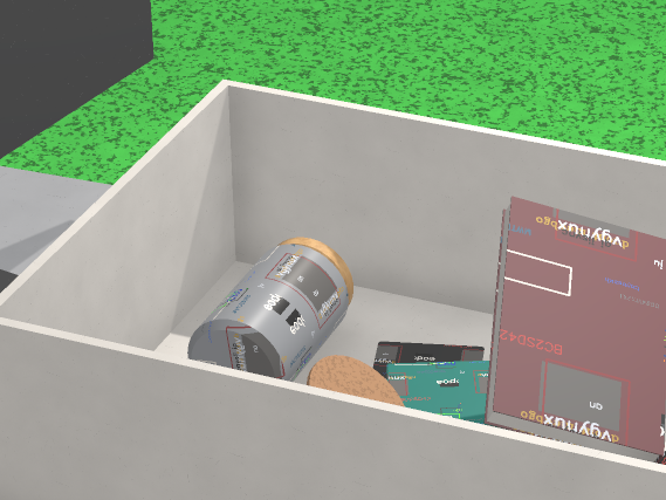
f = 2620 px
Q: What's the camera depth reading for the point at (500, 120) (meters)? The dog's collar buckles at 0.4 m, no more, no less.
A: 4.3 m.
